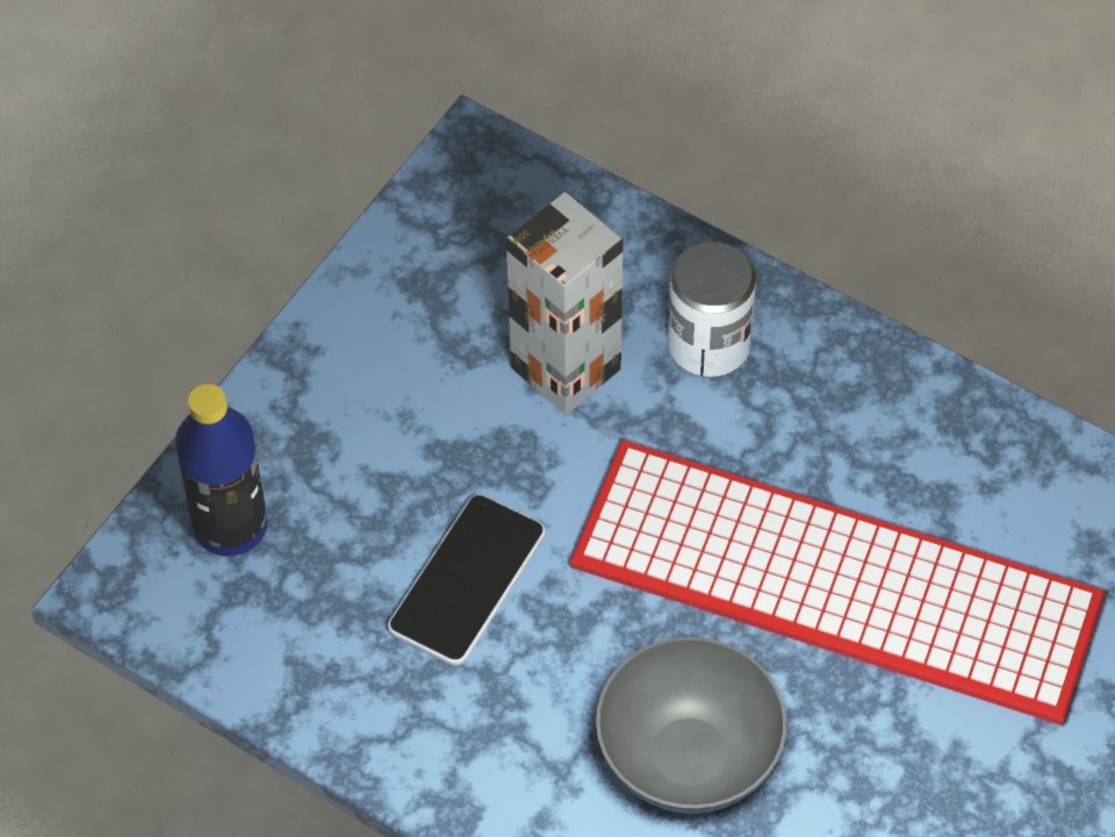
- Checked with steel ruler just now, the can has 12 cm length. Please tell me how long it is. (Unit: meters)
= 0.12
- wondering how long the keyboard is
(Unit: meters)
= 0.42
